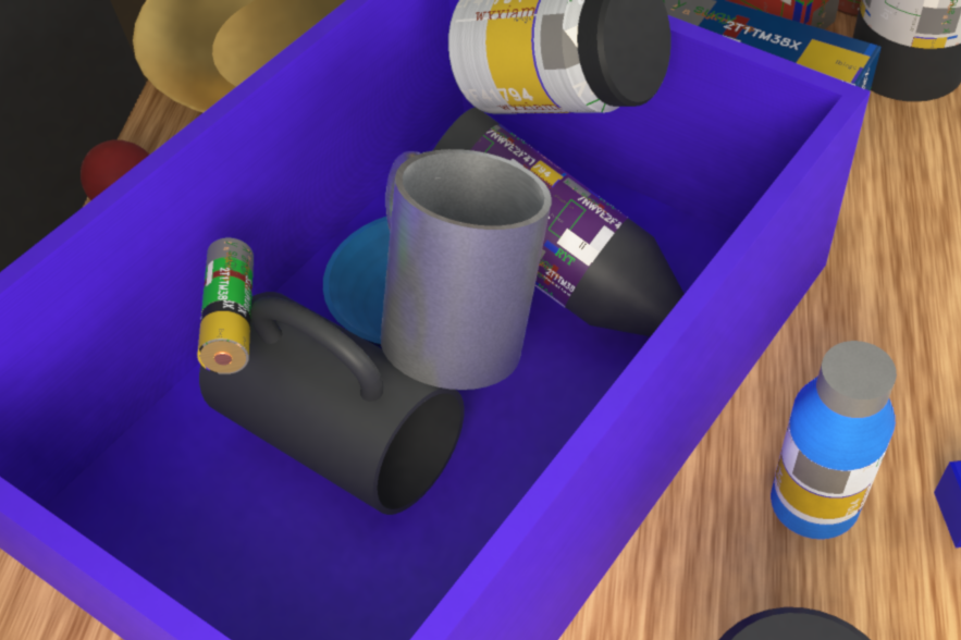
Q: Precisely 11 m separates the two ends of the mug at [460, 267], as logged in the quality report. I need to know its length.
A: Roughly 10.7 cm. The 11 m figure must have the wrong number or unit.
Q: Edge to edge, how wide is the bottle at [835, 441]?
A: 4.1 cm
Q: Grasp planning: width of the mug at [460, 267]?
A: 6.3 cm
